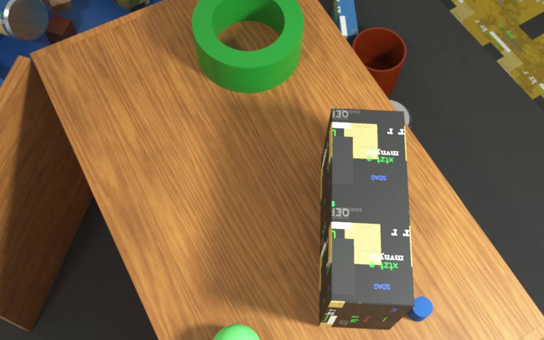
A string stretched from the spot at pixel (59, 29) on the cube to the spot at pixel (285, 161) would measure 60 centimetres.
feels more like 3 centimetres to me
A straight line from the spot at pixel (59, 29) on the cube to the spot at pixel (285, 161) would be 60 centimetres long.
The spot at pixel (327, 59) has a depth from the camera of 67 centimetres.
